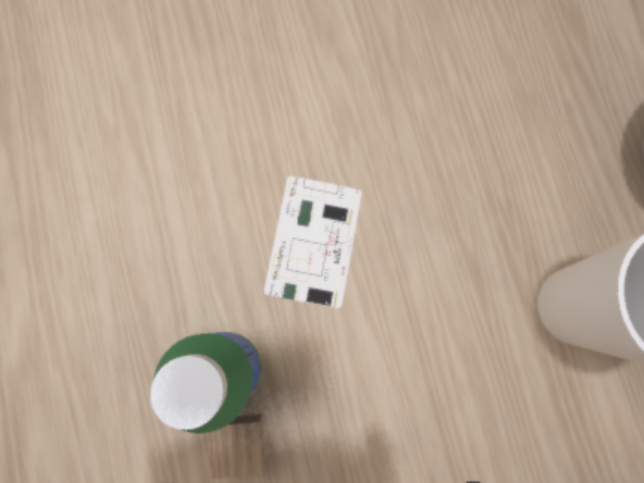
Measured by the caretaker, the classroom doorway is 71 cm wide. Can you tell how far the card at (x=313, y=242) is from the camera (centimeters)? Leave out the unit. 33.9
